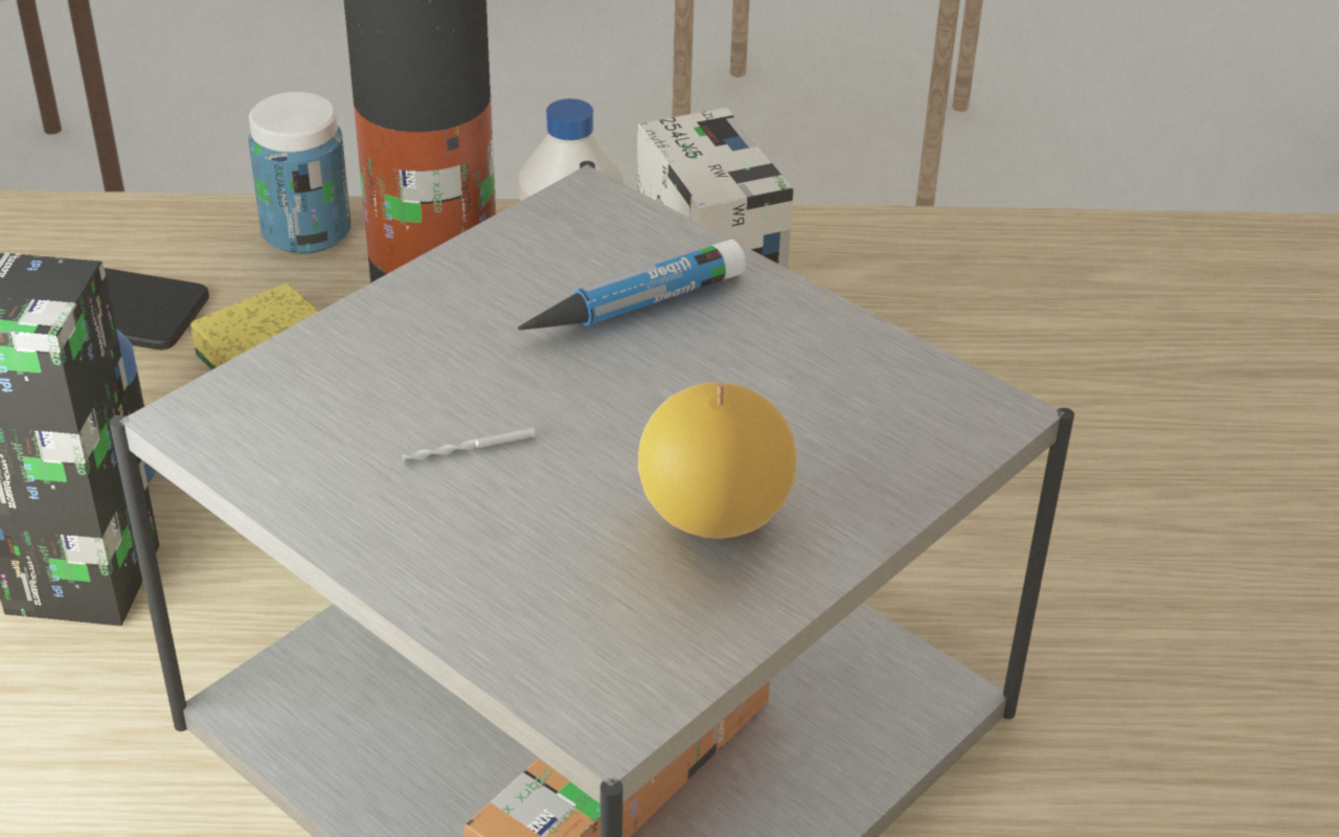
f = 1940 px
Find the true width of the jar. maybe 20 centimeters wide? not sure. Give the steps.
Distance from the camera ≈ 134.2 cm
Edges: (253, 179), (344, 167)
Apparent size = √((344 − 253)² + (179 − 167)²) = 92 px
Actual size = distance from the camera × apparent size ÷ focal length = 134.2 × 92 ÷ 1940 = 6.4 cm
